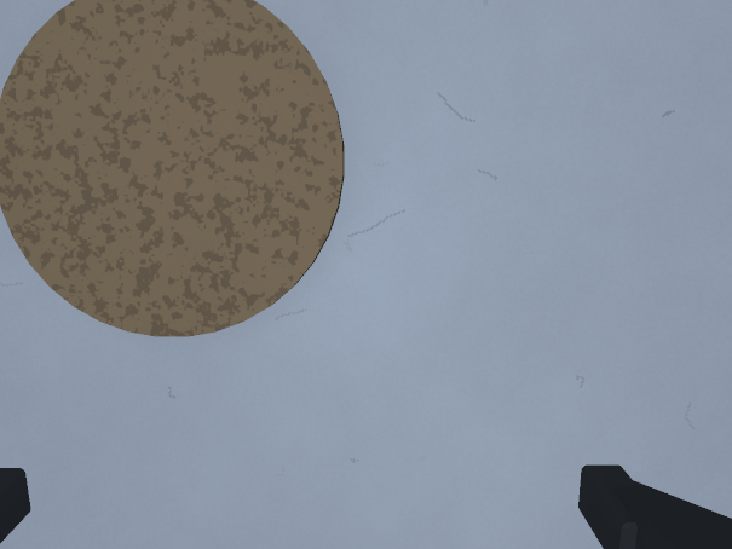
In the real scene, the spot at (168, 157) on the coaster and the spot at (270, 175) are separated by 0.026 m, point to point.
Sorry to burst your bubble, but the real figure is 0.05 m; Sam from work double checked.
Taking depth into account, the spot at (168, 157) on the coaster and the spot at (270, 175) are 0.05 m apart.
